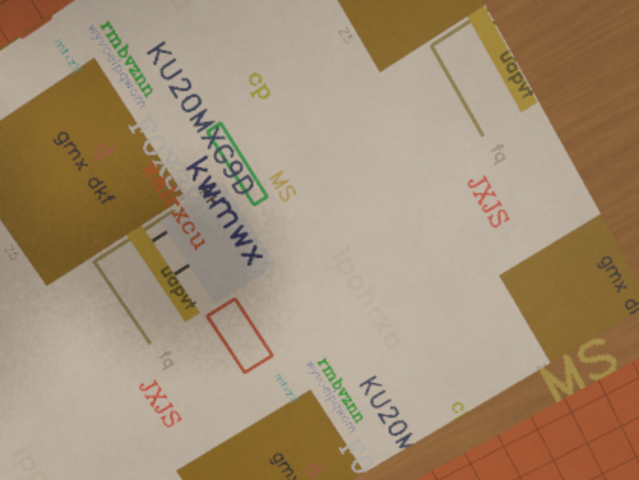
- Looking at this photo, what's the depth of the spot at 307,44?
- 32.7 centimetres
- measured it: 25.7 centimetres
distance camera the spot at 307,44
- 25.7 centimetres
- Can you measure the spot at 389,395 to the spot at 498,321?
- 4 centimetres
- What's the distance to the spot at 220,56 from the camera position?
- 25.6 centimetres
